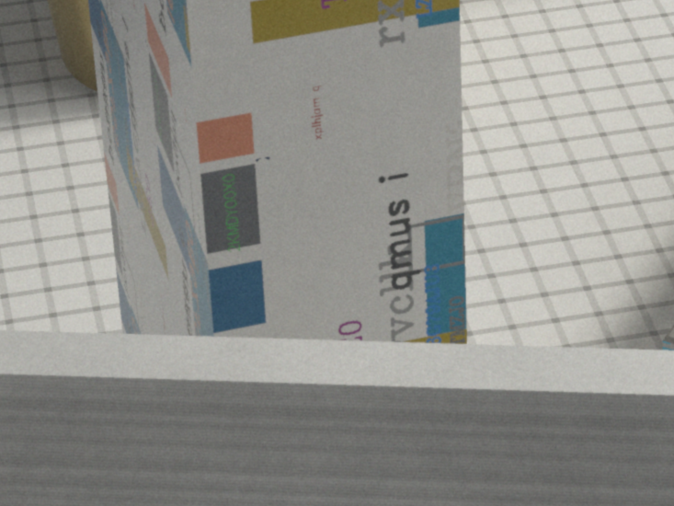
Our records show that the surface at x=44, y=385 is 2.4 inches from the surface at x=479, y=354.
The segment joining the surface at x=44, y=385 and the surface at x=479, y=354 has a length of 2.4 inches.
